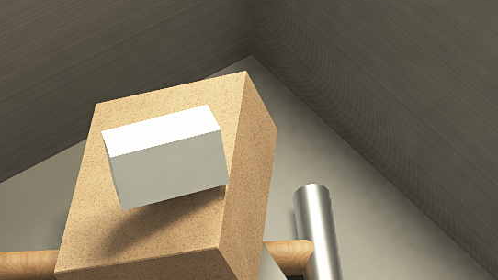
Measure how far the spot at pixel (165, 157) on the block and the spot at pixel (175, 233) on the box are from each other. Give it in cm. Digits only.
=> 4.8
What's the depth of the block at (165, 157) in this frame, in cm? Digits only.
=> 73
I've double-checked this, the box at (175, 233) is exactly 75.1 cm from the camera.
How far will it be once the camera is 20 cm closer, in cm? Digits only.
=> 55.1
